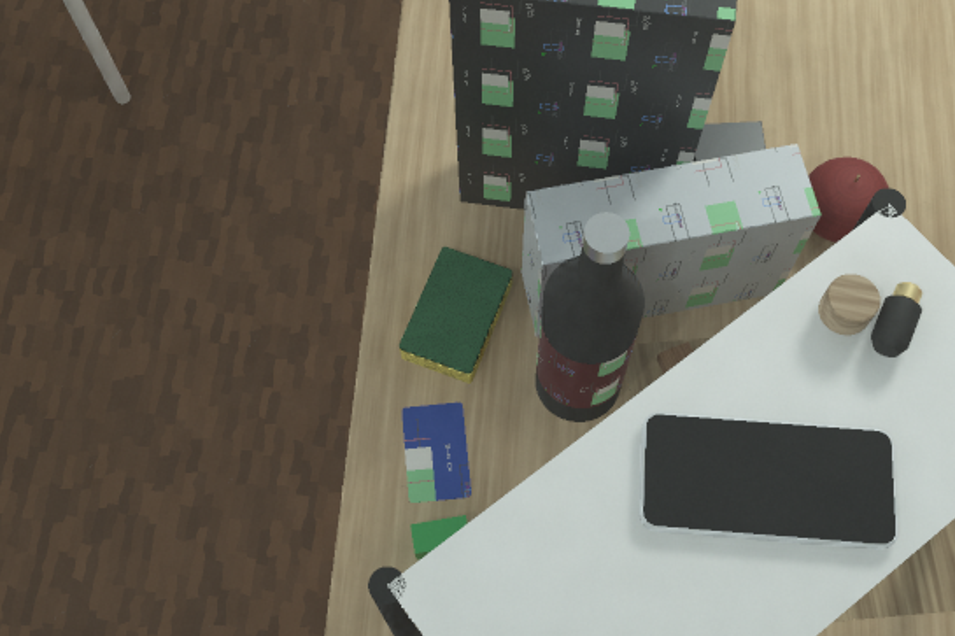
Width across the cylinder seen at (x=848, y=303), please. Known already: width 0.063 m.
0.063 m

